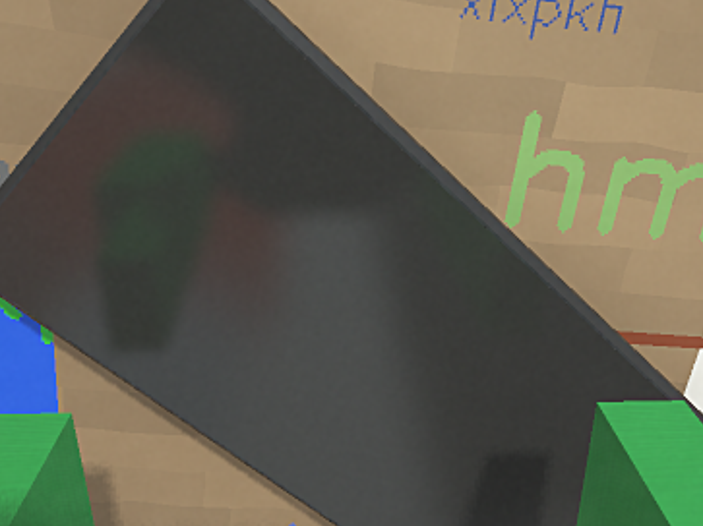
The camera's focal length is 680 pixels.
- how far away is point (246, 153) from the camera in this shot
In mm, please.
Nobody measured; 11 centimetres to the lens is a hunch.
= 107
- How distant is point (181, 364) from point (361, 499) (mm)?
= 46
